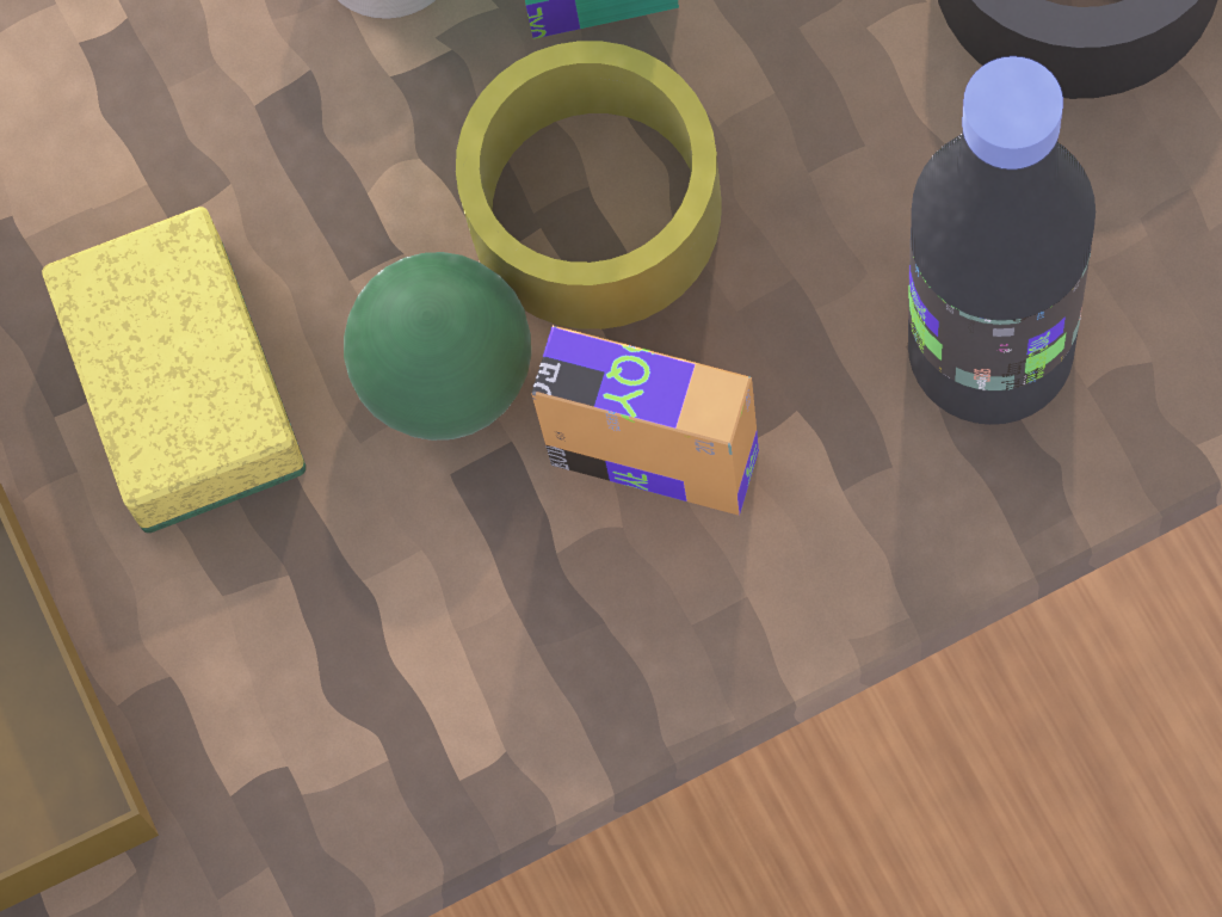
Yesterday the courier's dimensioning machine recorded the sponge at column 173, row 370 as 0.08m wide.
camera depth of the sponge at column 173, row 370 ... 1.71m
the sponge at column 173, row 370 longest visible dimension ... 0.13m
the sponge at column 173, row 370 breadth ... 0.08m
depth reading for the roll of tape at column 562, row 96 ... 1.76m
